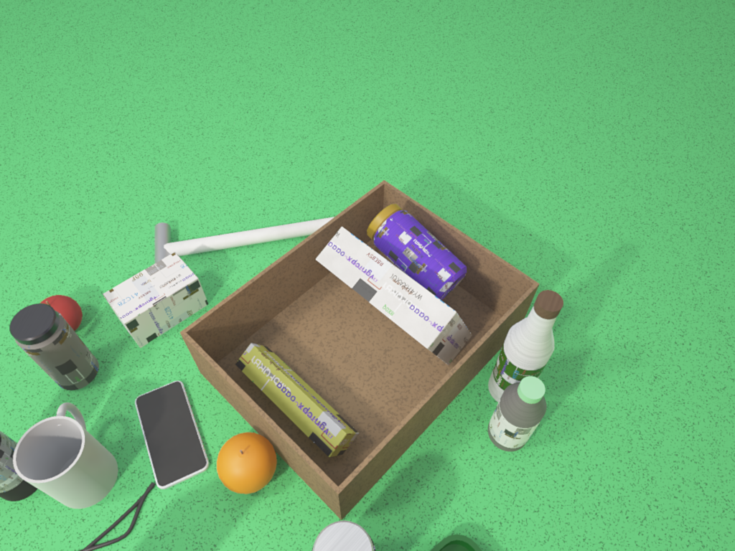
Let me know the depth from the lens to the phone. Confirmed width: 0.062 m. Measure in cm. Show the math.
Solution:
Actual span = 6.2 cm, as given
Opposite edges: (146, 442), (197, 426)
Span in pixels = sqrt((197 - 146)**2 + (442 - 426)**2) = 53 px
Focal length ~ 560 px
Distance = focal length * actual span / span in pixels = 560 * 6.2 / 53 = 65.5 cm
